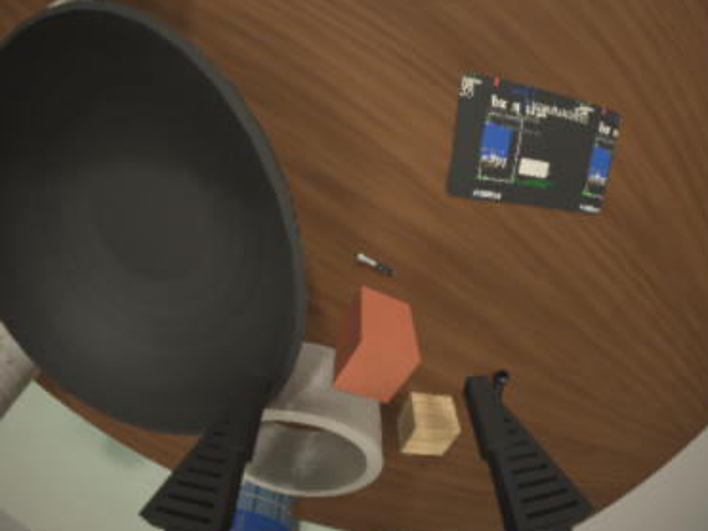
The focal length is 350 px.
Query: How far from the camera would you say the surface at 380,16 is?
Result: roughly 11.2cm
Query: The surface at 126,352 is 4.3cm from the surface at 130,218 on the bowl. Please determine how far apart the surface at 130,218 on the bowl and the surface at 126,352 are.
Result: 4.3cm
